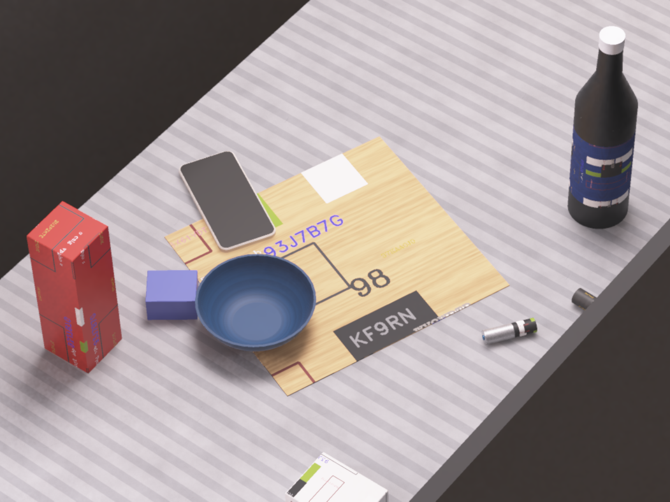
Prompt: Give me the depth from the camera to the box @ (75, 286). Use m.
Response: 3.08

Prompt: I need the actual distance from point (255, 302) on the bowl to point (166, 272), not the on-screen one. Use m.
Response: 0.11

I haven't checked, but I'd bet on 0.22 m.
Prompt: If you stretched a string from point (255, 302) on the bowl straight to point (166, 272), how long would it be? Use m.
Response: 0.11

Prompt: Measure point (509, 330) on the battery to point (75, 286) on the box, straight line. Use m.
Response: 0.53

